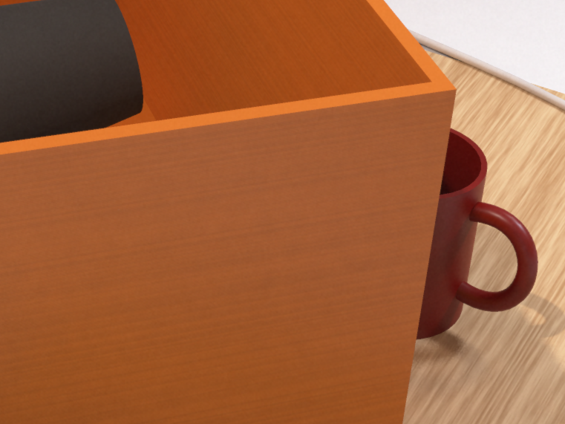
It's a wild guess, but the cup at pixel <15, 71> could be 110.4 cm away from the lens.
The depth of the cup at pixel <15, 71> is 84.8 cm.
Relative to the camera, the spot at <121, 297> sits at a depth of 71.2 cm.
